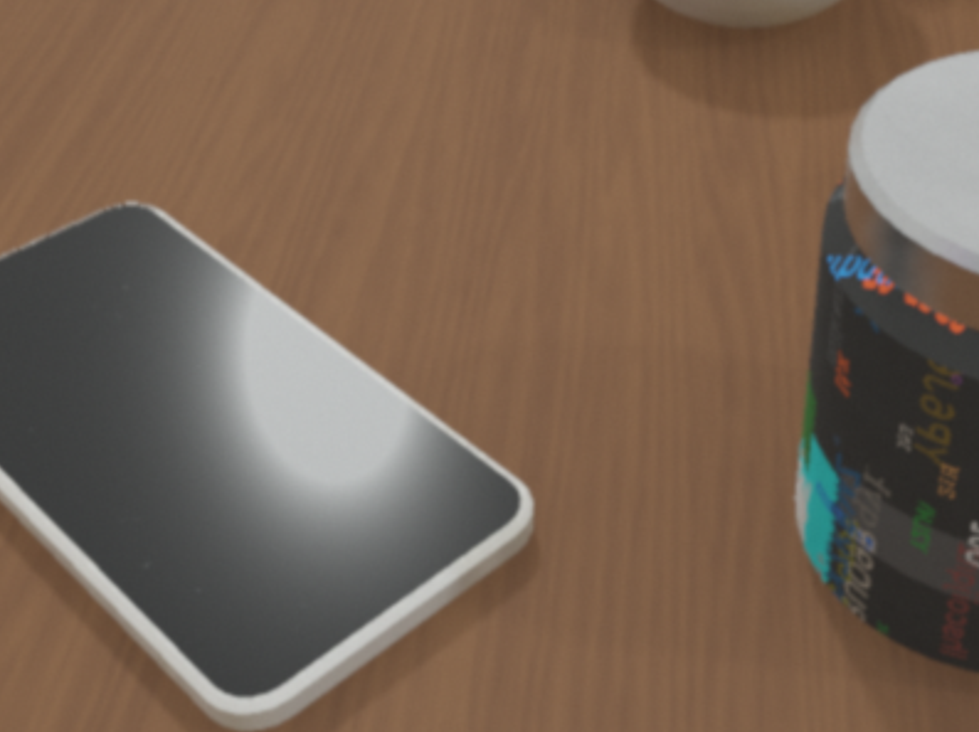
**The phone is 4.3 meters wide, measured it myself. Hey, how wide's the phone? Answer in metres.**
I think there's been a mix-up: it looks like 0.08 meters, not 4.3 meters.

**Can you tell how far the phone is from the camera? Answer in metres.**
Around 0.33 meters

